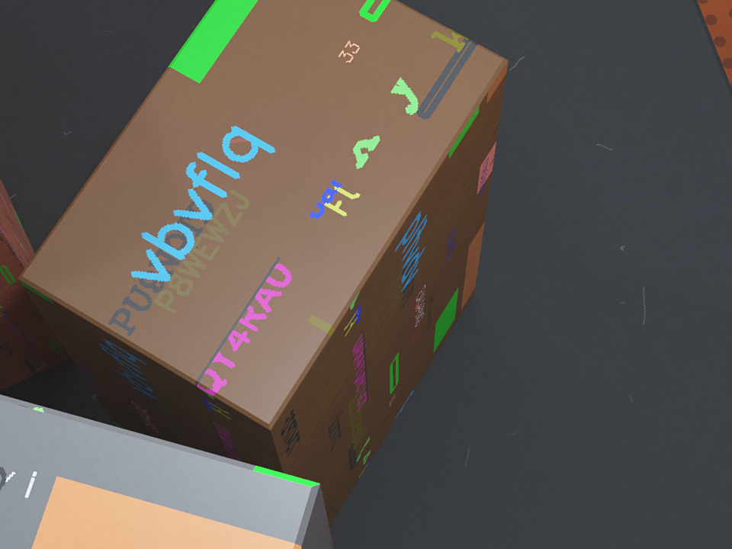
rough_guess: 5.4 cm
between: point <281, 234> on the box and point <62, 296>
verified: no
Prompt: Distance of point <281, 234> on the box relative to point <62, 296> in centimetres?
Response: around 4.6 cm

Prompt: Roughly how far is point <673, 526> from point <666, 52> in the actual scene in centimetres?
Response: around 15.2 cm

